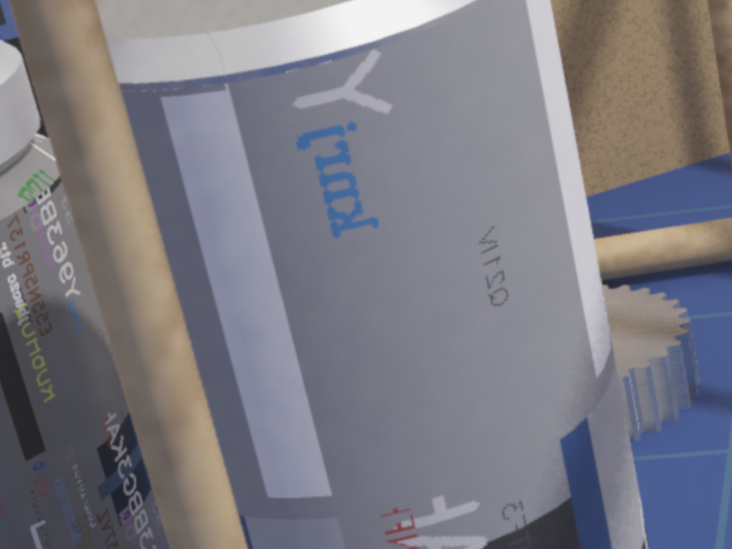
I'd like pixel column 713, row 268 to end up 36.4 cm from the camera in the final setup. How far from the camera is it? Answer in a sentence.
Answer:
Pixel column 713, row 268 is at a depth of 44.4 cm.
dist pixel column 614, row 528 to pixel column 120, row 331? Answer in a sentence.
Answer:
Measured in 3D, the distance from pixel column 614, row 528 to pixel column 120, row 331 is 13 cm.
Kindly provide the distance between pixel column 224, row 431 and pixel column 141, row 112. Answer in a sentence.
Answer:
Measured in 3D, the distance from pixel column 224, row 431 to pixel column 141, row 112 is 4.3 cm.
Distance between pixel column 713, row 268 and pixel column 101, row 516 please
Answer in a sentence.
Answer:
The direct distance between pixel column 713, row 268 and pixel column 101, row 516 works out to 16.6 cm.
